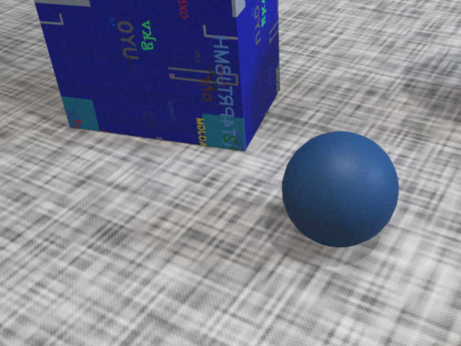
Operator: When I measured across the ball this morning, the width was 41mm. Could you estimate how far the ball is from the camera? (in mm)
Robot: 195mm.
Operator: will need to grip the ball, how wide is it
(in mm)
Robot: 41mm.
